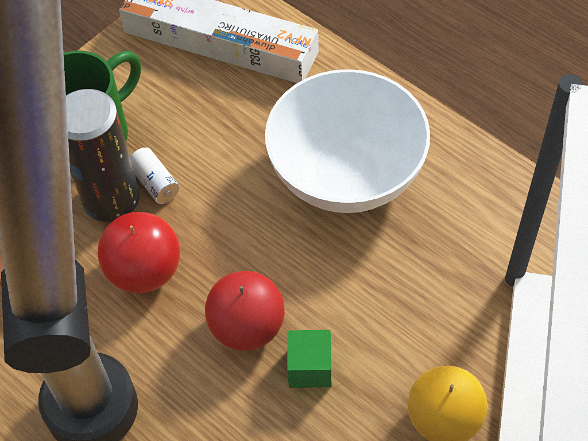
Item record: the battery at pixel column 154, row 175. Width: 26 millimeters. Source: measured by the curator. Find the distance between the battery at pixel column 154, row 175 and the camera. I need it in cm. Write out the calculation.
Real span ≈ 2.6 cm (as stated)
Edge pixels: (142, 184), (164, 166)
Apparent span = √((164 - 142)² + (184 - 166)²) = 28 px
Focal length ≈ 1090 px
Depth = focal length × real span / apparent span = 1090 × 2.6 / 28 = 101.2 cm
